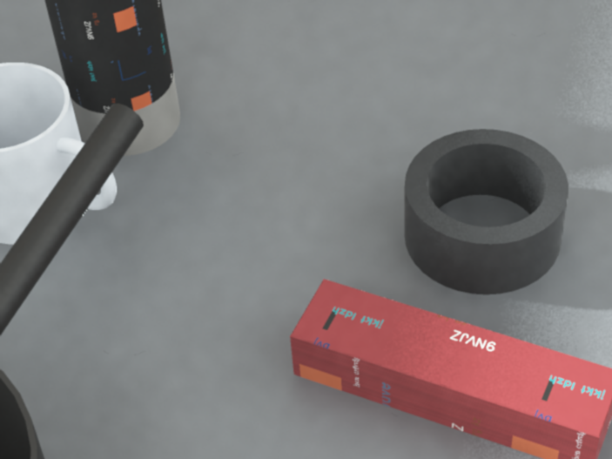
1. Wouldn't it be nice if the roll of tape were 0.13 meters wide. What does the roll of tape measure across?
0.101 meters wide.
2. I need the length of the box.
Around 0.189 meters long.
